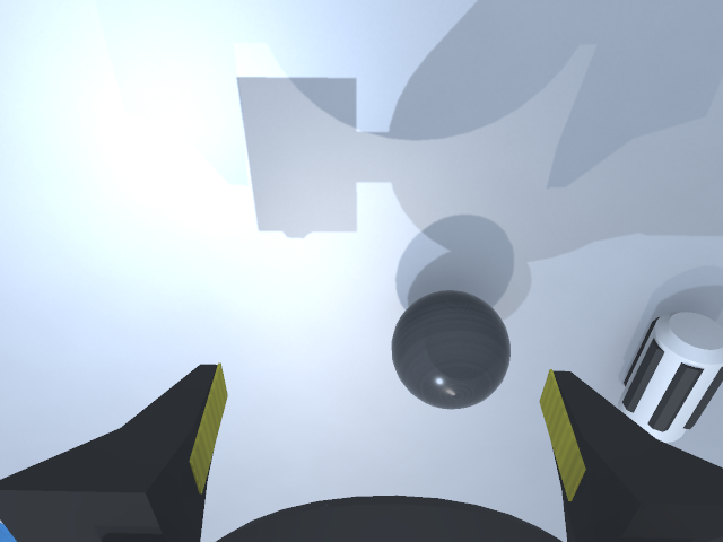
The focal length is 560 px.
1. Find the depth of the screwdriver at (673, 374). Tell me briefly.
That's 17 centimetres.
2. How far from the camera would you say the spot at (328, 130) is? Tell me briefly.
Estimated at 14.2 centimetres.
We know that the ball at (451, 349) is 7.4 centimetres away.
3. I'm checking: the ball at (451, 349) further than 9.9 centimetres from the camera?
nope
